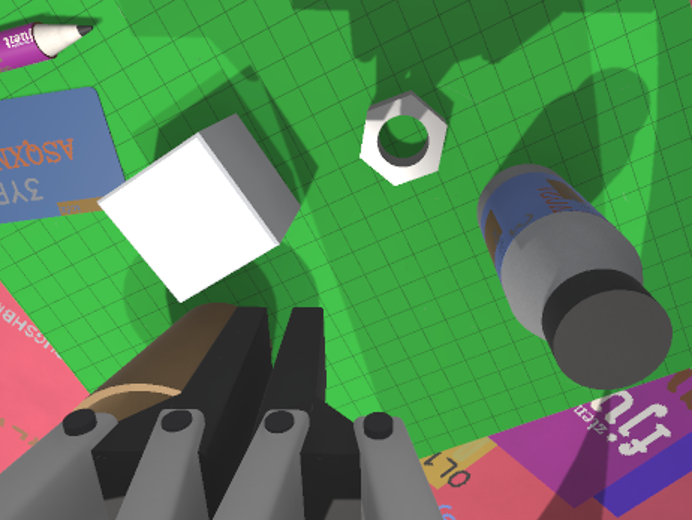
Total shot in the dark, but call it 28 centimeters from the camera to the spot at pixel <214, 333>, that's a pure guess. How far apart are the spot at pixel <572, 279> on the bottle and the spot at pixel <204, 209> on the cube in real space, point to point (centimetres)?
12.9

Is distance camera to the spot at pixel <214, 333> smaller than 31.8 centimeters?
Yes.

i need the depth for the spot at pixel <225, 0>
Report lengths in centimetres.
21.7

